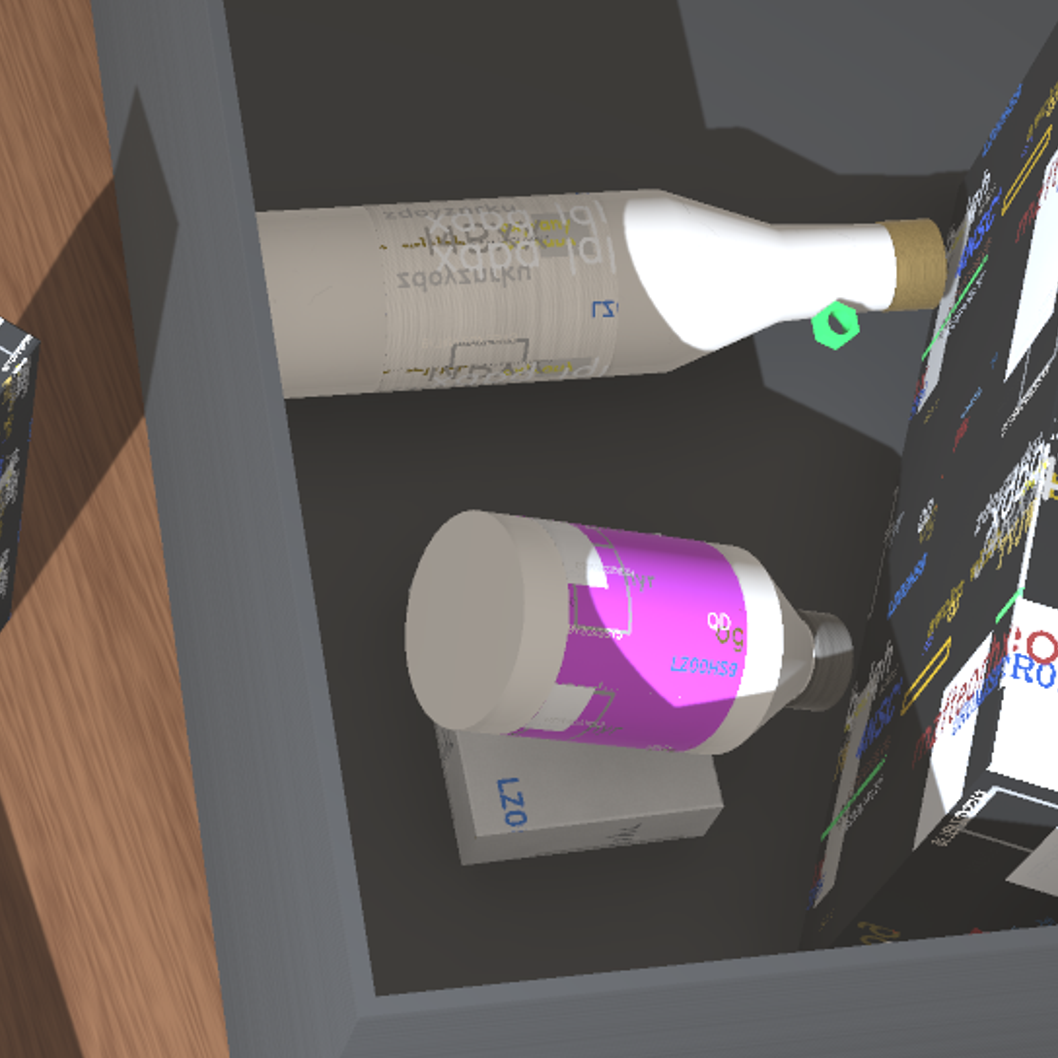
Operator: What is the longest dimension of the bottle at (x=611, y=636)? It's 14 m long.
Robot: Roughly 13.8 cm. The 14 m figure must have the wrong number or unit.
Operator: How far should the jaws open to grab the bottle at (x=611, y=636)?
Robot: Around 6.2 cm.
